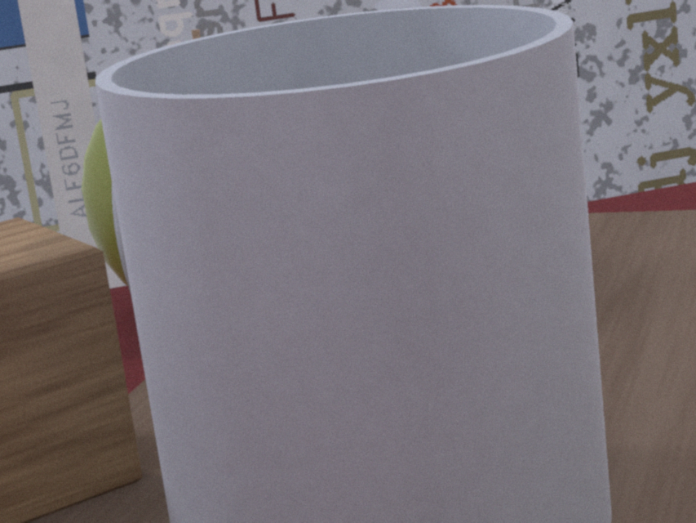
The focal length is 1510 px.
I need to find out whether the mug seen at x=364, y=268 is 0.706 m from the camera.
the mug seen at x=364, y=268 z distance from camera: 0.255 m
